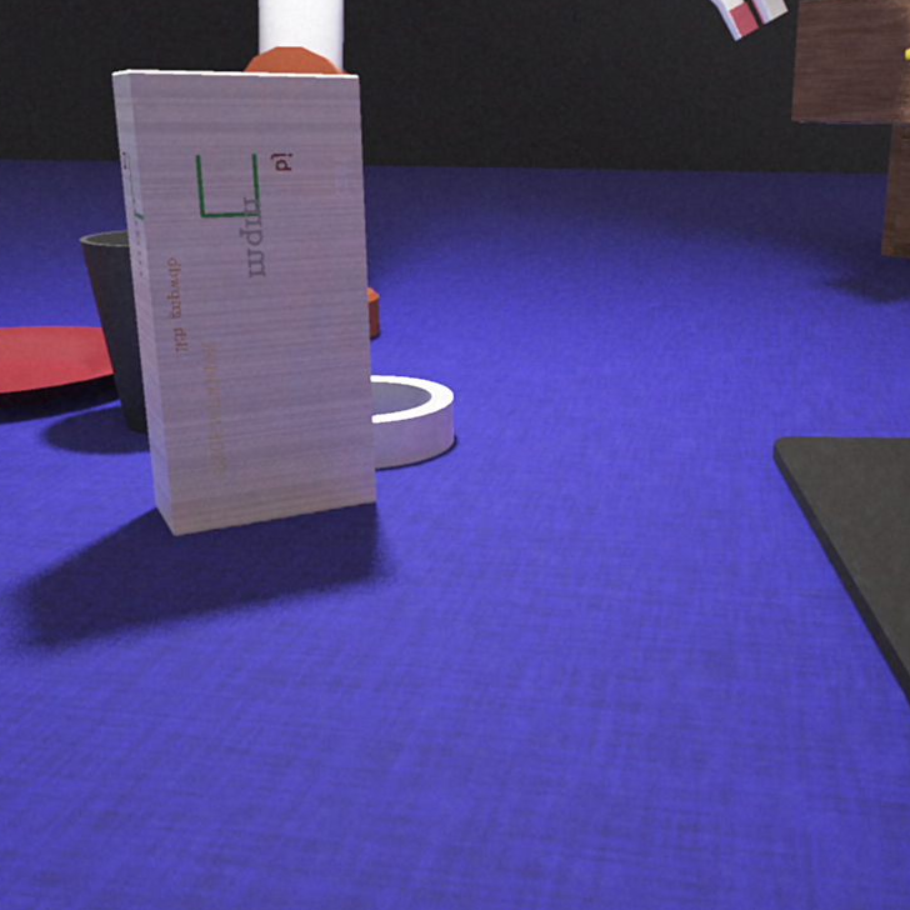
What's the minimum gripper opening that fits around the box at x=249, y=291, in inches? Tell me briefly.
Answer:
Just about 3.7 in.
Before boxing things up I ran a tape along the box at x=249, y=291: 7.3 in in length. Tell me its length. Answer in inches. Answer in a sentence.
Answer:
It's 7.3 in long.
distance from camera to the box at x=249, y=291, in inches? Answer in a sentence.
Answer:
It's 17.7 in away.
